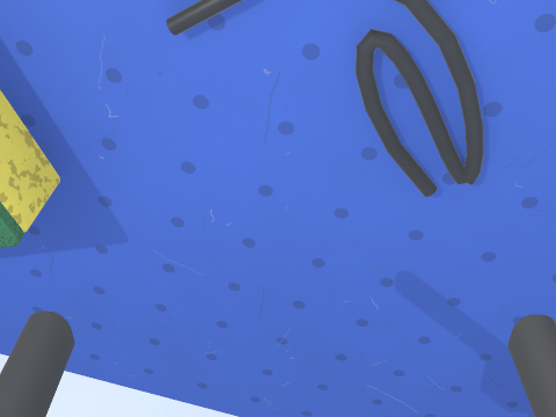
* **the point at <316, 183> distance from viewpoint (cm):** 22
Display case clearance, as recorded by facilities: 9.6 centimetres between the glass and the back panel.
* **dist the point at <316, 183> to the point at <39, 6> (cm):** 11
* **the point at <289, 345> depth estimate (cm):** 29
